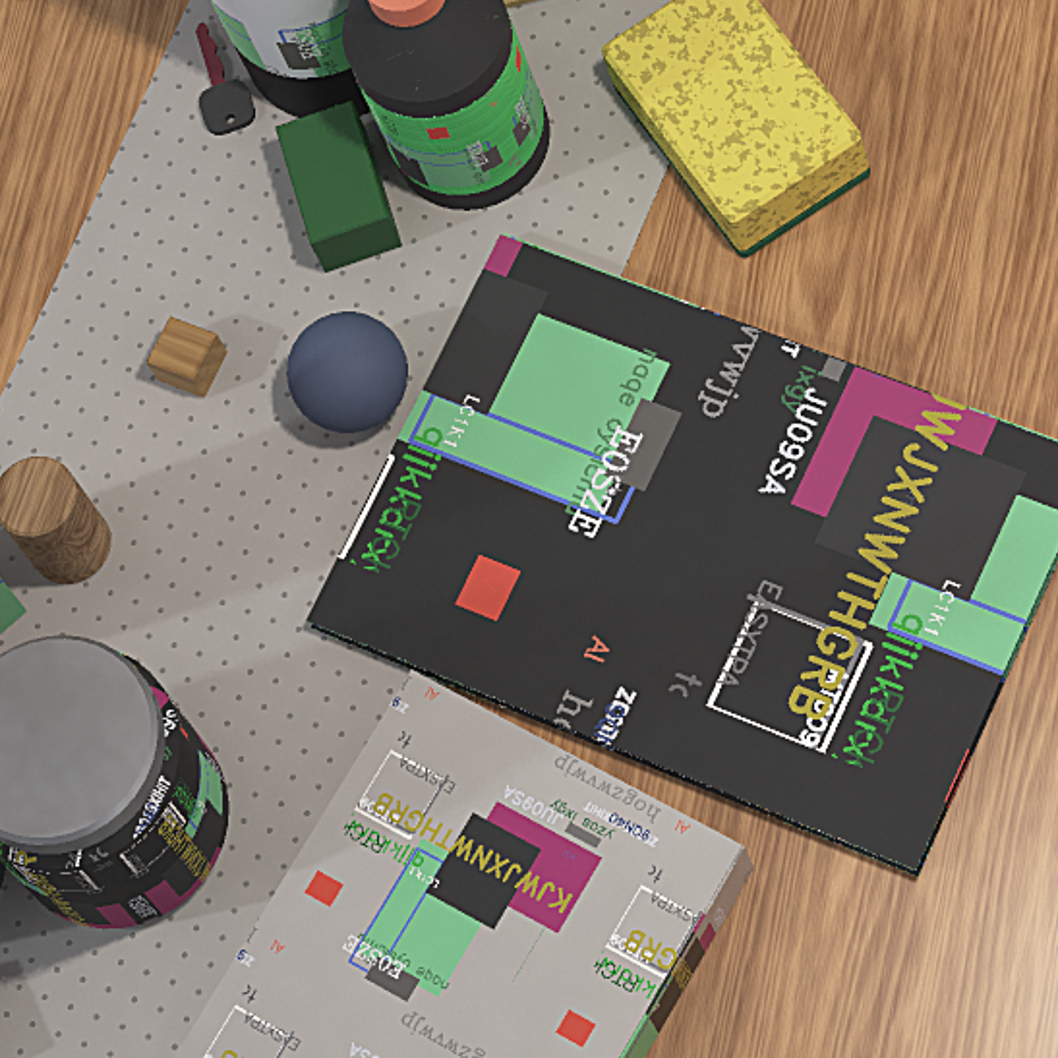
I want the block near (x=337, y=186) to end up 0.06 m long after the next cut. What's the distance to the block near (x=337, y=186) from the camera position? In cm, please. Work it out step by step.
Physical span: about 6.1 cm
Endpoints: (314, 112), (361, 259)
Span in pixels = sqrt((361 - 314)^2 + (259 - 112)^2) = 154 px
Focal length: about 4630 px
Depth = focal length * physical span / span in pixels = 4630 * 6.1 / 154 = 183.4 cm
